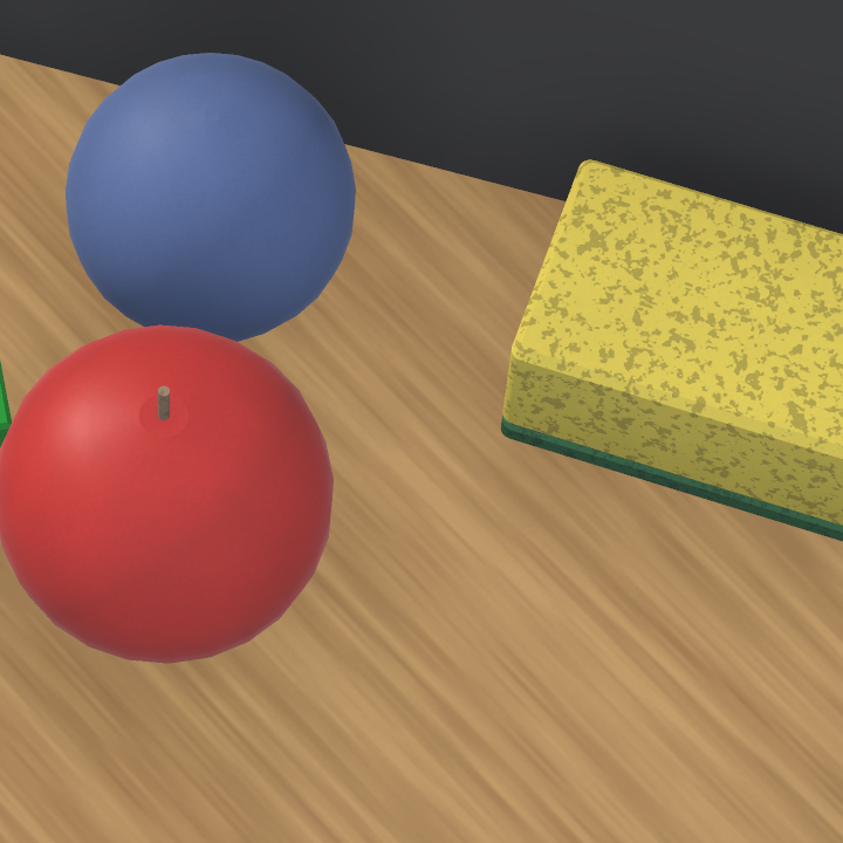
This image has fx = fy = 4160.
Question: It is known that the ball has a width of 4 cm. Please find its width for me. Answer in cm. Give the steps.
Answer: True span: about 4.0 cm (given)
So the width is 4.0 cm.
